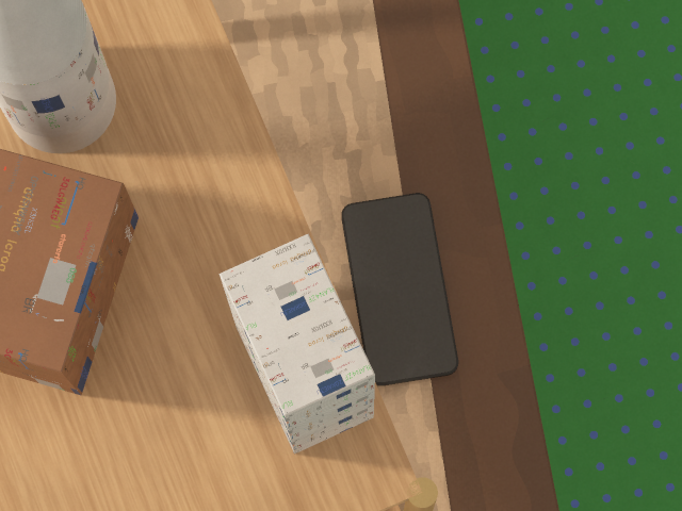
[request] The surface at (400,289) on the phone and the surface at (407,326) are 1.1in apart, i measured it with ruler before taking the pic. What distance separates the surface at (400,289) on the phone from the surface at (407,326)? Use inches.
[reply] 1.1
